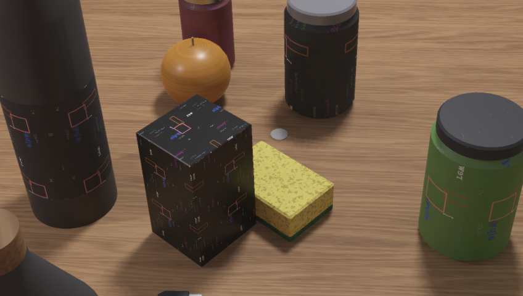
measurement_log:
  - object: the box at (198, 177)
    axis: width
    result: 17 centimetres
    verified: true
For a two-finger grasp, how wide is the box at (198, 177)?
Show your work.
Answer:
Real size ≈ 17.0 cm (from the question)
So the width is 17.0 cm.
